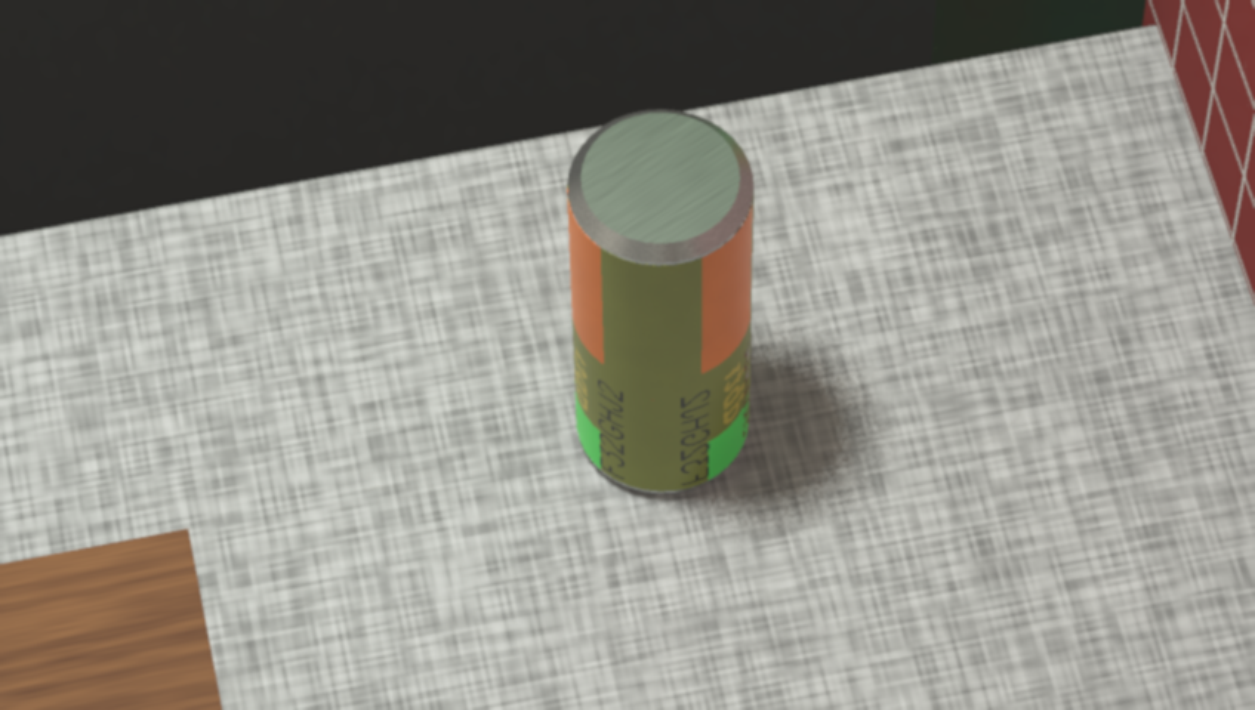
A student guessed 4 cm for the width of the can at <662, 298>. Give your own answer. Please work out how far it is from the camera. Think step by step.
Physical size ≈ 5.2 cm
Opposite edges: (572, 301), (751, 301)
Size in pixels = 751 - 572 = 179 px
Focal length ≈ 4510 px
Depth = focal length * physical size / size in pixels = 4510 * 5.2 / 179 = 131.0 cm
